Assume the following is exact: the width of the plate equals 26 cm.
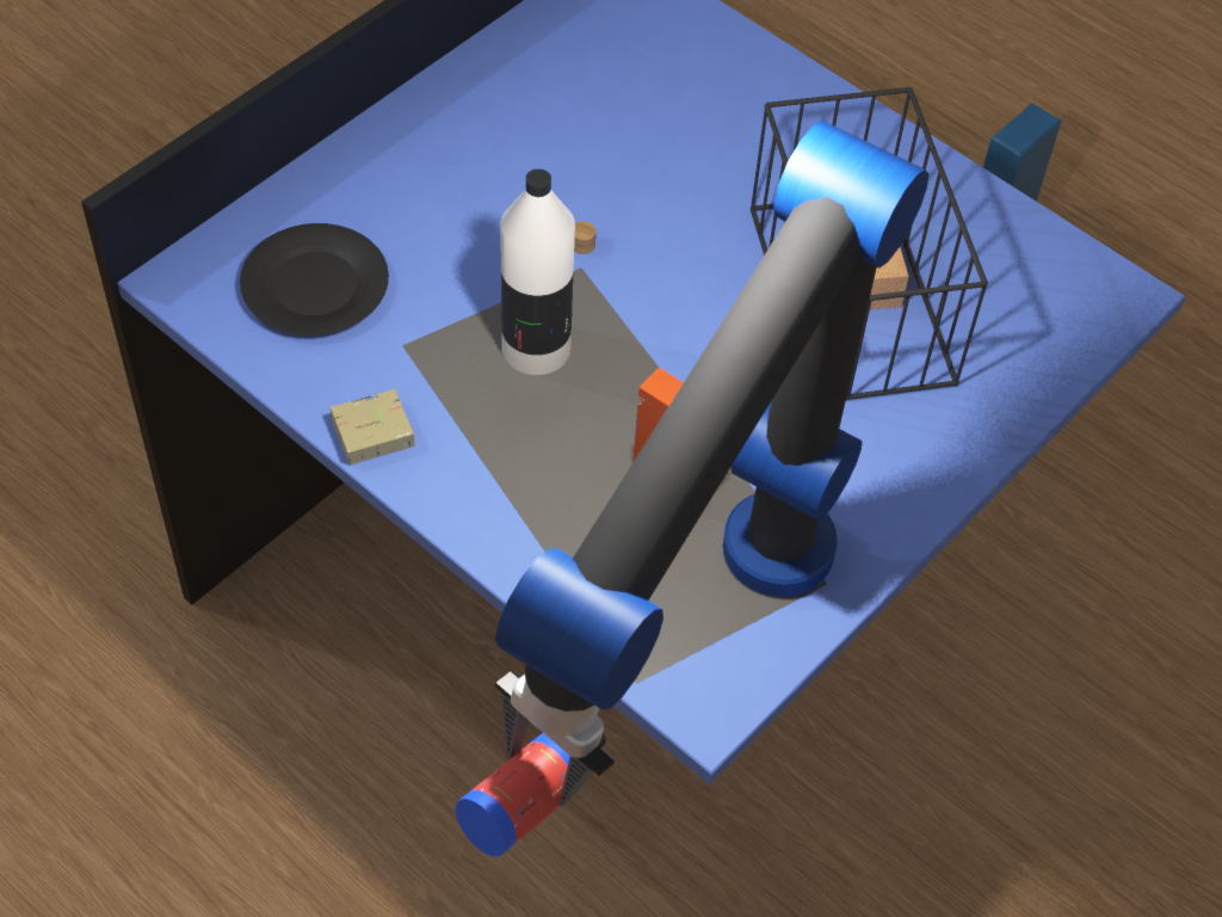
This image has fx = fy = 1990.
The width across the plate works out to 26 cm.
